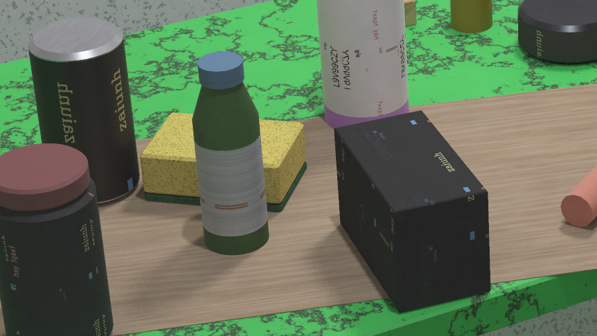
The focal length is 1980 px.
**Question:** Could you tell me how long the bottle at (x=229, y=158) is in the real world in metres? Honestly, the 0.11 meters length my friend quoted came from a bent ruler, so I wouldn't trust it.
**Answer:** 0.14

